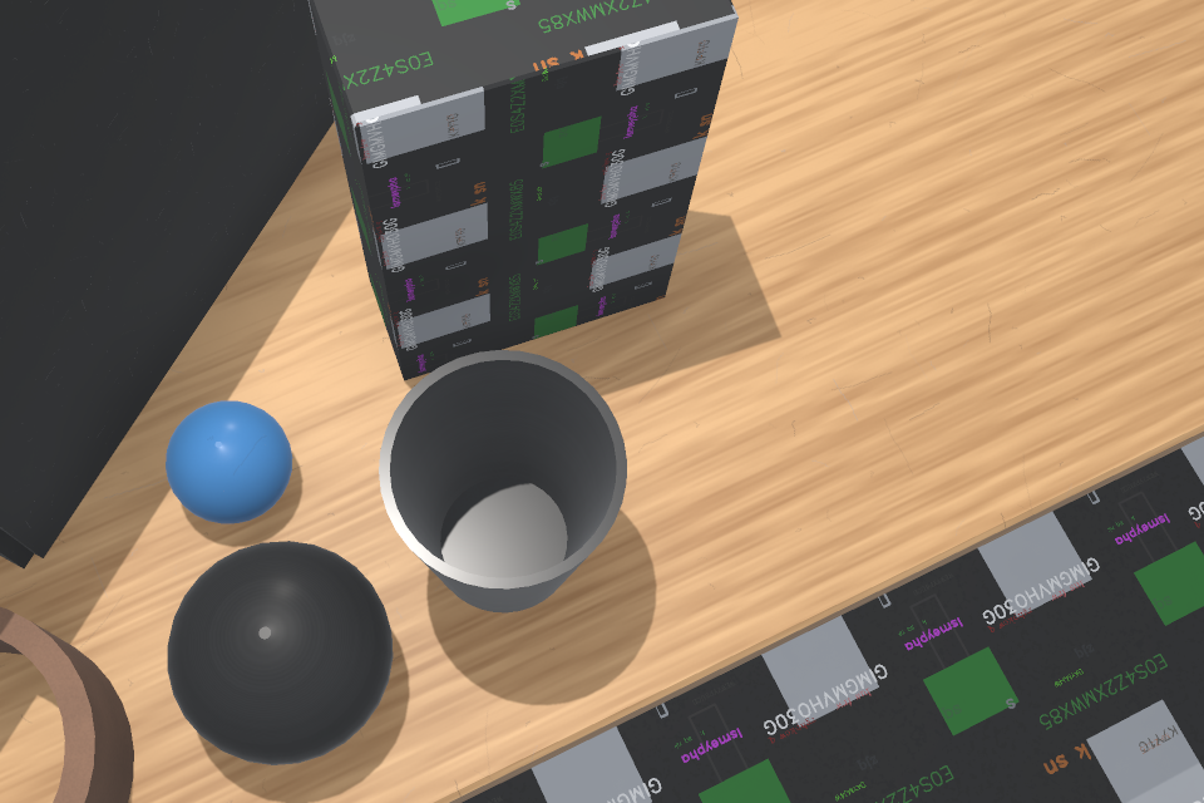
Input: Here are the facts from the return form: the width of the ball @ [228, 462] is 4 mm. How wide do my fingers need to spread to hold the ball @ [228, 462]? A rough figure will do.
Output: It looks closer to 4 cm, so I'd double-check that 4 mm.
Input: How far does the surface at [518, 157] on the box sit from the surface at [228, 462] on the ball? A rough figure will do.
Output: 15 cm
